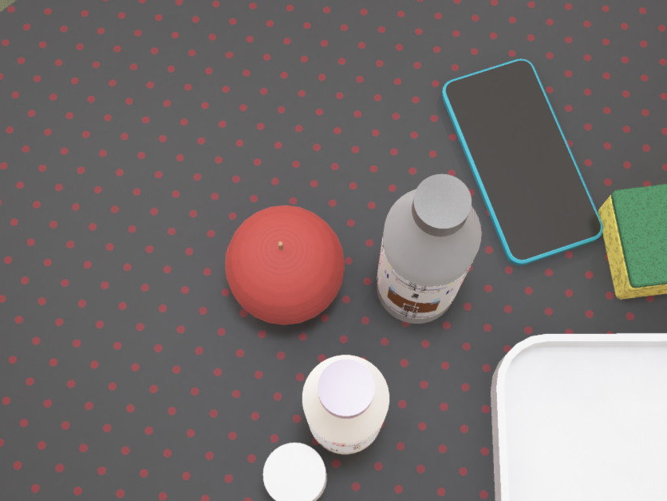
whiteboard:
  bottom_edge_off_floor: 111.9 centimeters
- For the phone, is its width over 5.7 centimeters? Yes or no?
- Yes
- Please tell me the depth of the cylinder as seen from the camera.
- That's 53 centimeters.
